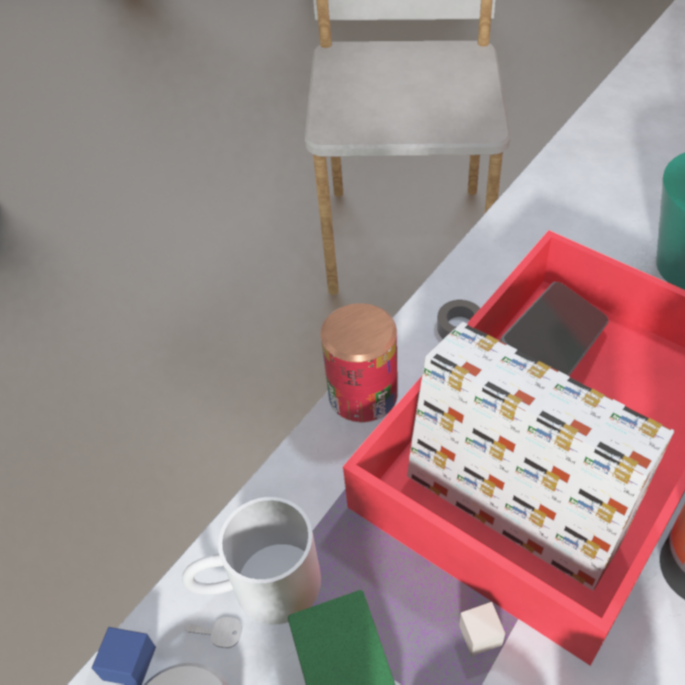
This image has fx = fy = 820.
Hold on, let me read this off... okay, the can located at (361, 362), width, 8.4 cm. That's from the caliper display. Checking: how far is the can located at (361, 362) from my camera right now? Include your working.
True span = 8.4 cm (as stated)
Edges: (324, 363), (396, 362)
Span in pixels = √((396 - 324)² + (363 - 362)²) = 72 px
Depth = focal length · true span / span in pixels = 820 · 8.4 / 72 = 95.7 cm
